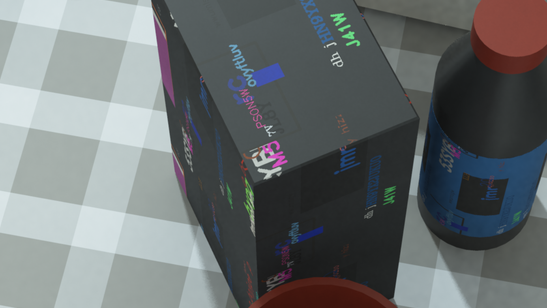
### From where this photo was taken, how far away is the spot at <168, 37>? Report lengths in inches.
25.1 inches

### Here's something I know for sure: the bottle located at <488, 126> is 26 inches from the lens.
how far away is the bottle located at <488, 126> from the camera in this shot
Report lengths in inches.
26 inches

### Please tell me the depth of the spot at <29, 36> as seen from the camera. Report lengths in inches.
32 inches

